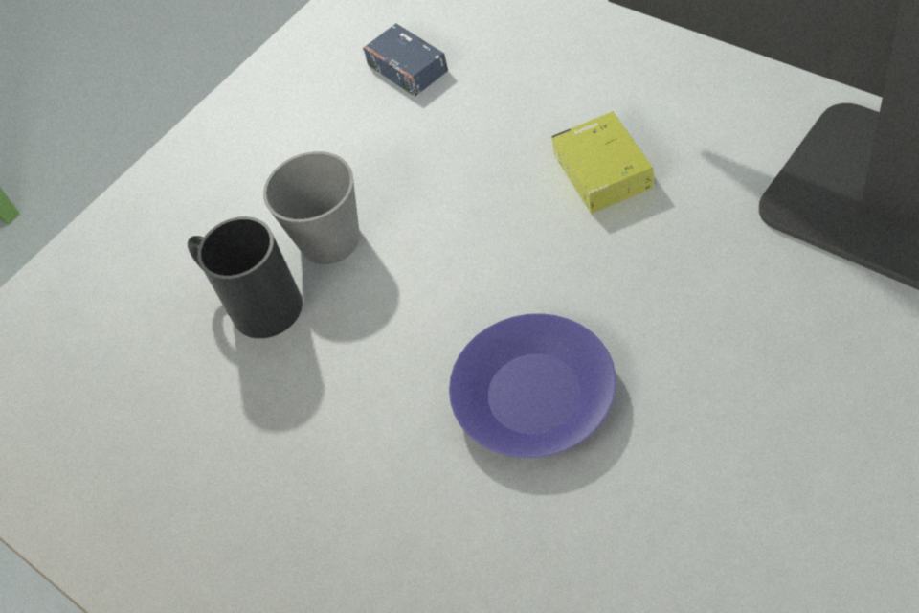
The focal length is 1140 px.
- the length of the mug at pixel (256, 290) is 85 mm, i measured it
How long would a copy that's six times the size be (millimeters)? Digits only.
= 510
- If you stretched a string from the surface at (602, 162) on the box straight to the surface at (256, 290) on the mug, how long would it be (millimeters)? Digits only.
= 260
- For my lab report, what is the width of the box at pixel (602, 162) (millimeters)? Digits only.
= 54
